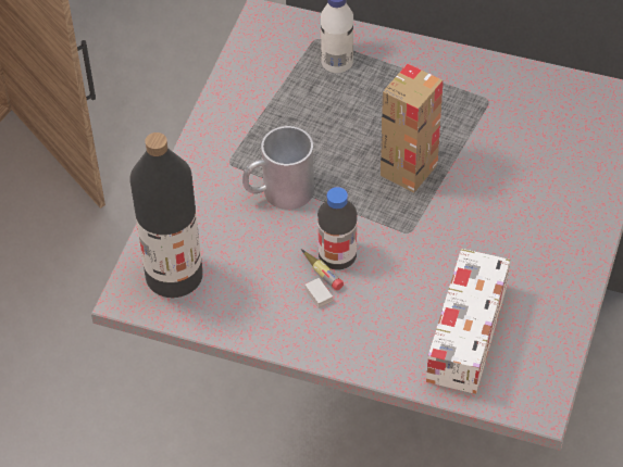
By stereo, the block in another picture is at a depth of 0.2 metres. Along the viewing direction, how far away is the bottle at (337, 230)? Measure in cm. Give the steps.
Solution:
Real span ≈ 5.6 cm
Opposite edges: (318, 228), (356, 228)
Apparent span = 356 - 318 = 38 px
Focal length ≈ 1710 px
Distance = focal length × real span / apparent span = 1710 × 5.6 / 38 = 252.0 cm
